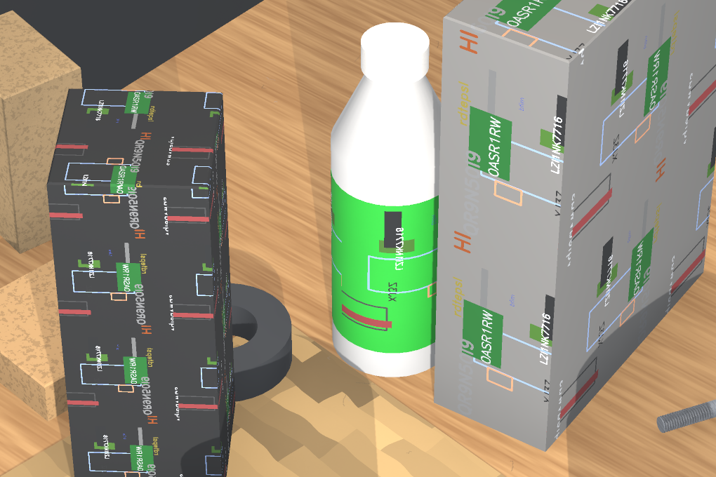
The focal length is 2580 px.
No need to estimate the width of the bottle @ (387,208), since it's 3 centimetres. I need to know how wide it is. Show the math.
Actual span = 3.0 cm (as stated)
Answer: 3.0 cm
